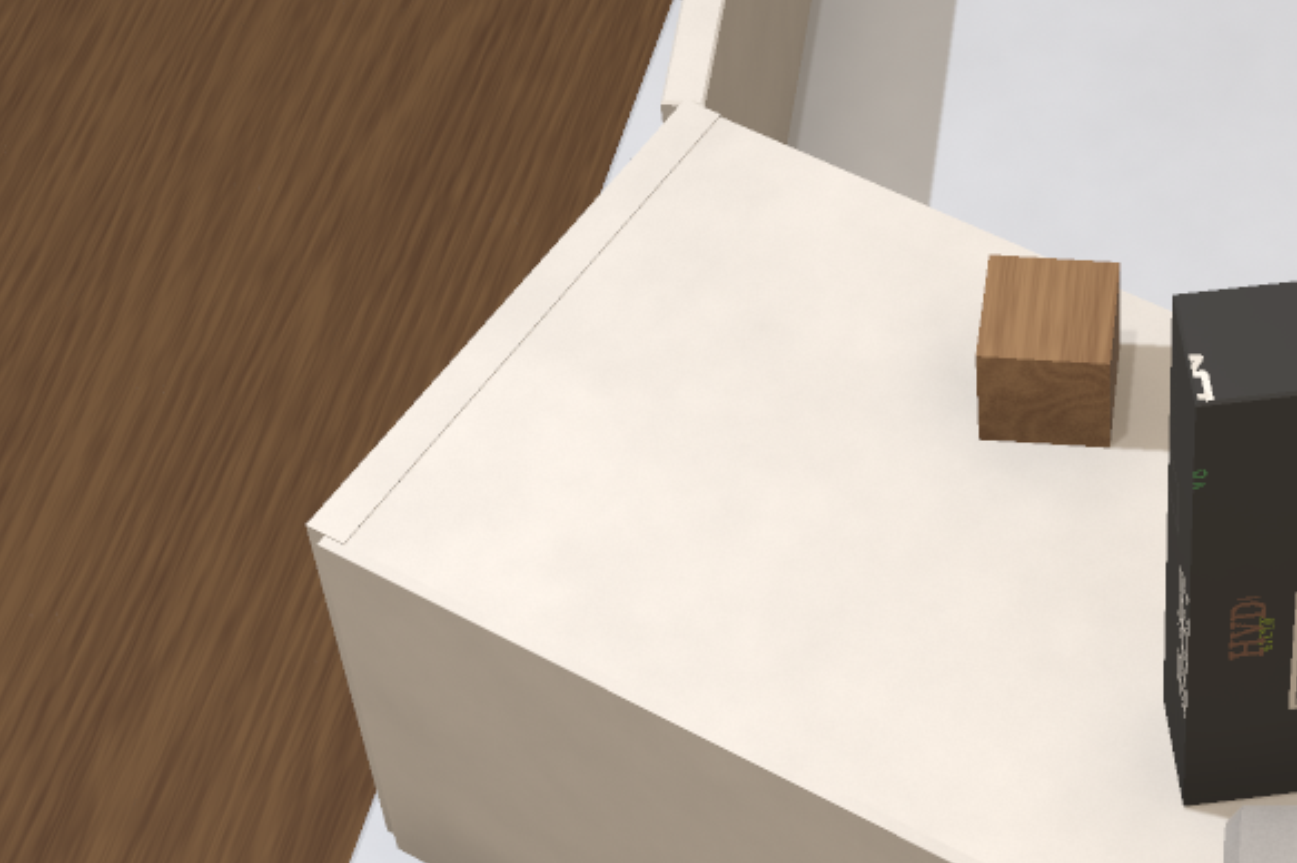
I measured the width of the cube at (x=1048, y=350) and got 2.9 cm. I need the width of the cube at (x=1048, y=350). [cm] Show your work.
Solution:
Actual span = 2.9 cm (as stated)
So the width is 2.9 cm.
